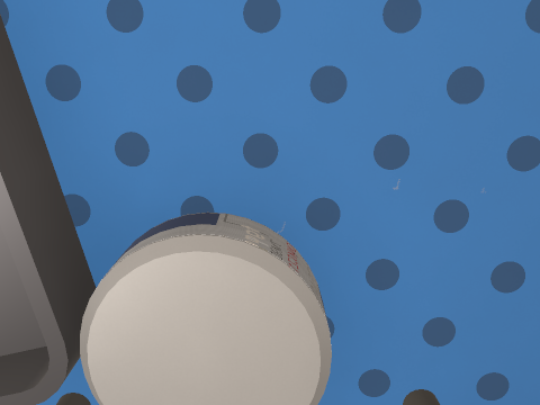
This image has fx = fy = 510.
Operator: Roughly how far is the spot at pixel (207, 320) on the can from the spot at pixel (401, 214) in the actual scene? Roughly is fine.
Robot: Approximately 8 cm.
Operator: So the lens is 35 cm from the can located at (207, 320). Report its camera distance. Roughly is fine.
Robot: 35 cm.
